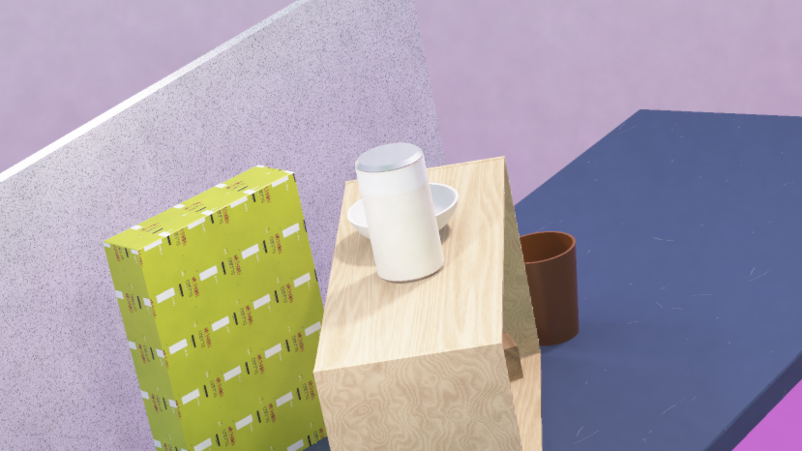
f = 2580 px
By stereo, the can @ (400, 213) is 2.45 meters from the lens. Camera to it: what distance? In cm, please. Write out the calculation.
Depth = 245.0 cm (as stated)
No estimate is needed, so the answer is 245.0 cm.
